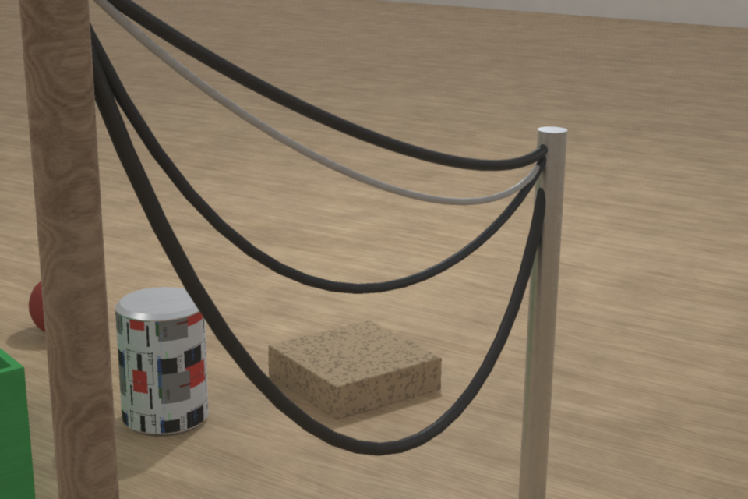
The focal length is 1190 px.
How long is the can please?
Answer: The true length of the can, not its pixel size, is 12.6 cm.
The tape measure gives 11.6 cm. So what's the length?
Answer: The true length of the can, not its pixel size, is 11.6 cm.
